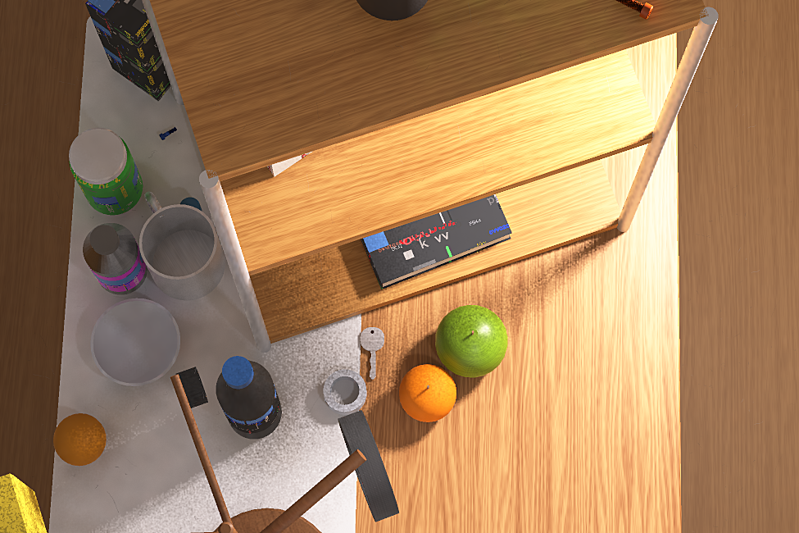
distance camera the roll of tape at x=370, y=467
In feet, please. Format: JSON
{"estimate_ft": 5.8}
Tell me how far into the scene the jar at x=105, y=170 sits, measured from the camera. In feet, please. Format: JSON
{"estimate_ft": 6.7}
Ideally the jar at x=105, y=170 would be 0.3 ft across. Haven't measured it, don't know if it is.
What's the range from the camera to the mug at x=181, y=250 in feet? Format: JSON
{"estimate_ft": 7}
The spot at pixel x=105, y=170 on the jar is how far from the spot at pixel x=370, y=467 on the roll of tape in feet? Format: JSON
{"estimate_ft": 1.6}
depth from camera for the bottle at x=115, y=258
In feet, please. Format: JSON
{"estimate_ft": 6.7}
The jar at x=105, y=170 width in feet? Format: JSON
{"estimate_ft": 0.2}
